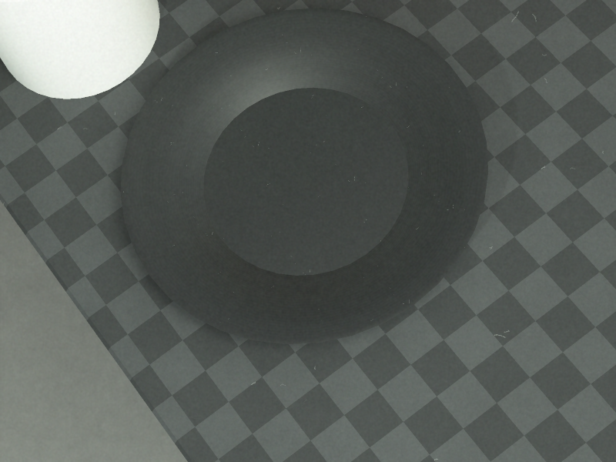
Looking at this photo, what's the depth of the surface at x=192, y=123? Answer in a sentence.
I'd estimate 742 millimetres.
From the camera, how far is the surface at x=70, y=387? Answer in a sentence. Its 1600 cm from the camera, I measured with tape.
That 1600 cm doesn't fit this picture. I'd estimate 1559 millimetres.
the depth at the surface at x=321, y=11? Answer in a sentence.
That's 750 millimetres.
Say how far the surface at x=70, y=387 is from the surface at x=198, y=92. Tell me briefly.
Looks like 871 millimetres.
